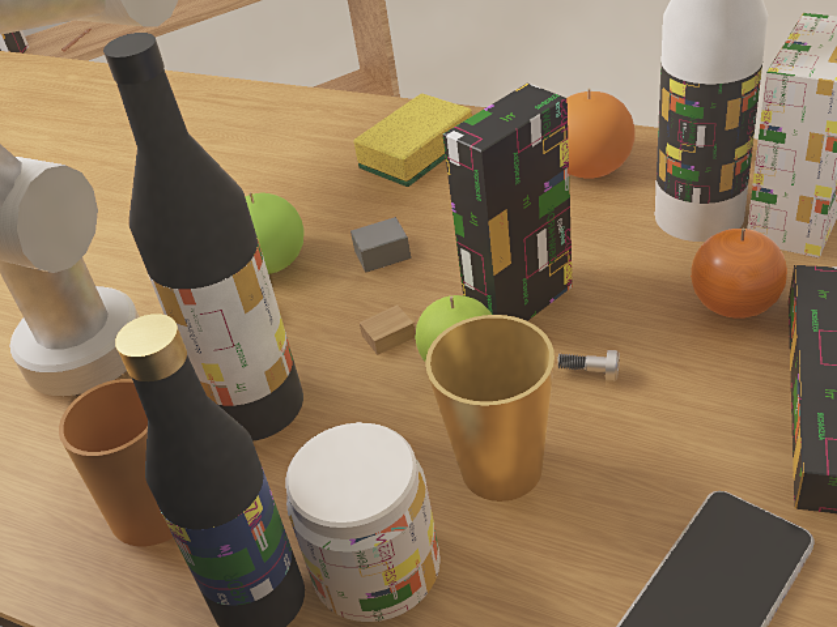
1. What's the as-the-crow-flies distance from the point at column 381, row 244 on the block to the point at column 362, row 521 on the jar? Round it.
35 centimeters
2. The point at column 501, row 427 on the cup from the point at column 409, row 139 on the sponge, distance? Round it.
43 centimeters
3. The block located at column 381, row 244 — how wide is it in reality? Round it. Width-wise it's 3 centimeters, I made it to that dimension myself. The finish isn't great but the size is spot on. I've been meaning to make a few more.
3 centimeters
